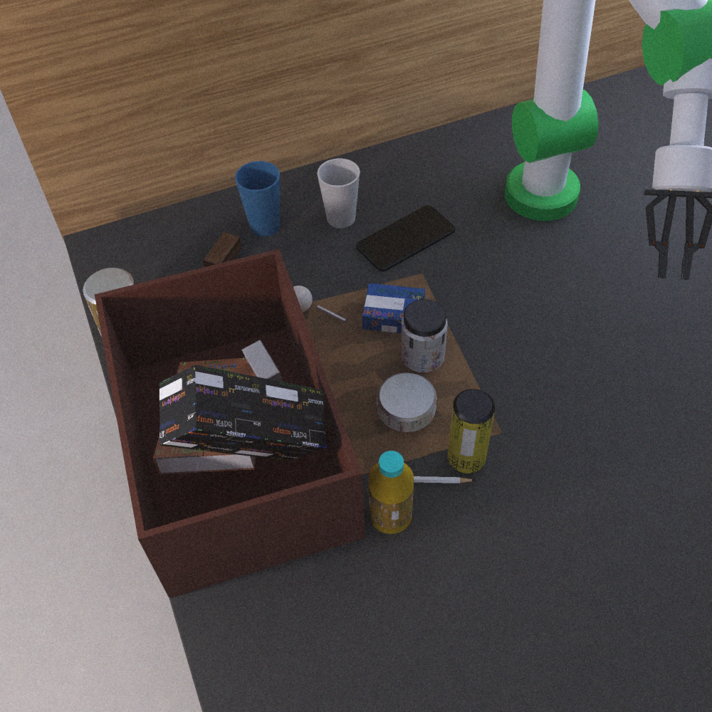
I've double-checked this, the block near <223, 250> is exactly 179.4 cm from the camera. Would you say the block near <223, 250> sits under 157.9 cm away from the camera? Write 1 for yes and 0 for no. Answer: 0
